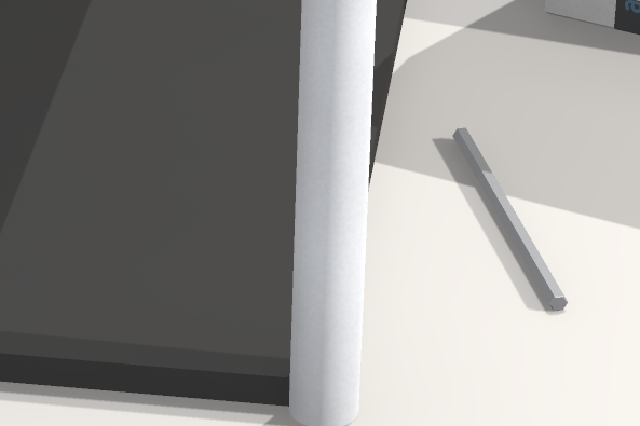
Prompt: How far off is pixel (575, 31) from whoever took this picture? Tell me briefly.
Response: I'd say 0.775 m.

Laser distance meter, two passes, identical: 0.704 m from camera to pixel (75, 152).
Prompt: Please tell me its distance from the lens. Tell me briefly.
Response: Using the given value, 0.704 m.

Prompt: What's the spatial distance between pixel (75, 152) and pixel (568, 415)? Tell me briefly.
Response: I get 0.131 m.

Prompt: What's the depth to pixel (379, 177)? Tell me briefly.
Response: 0.712 m from the camera.

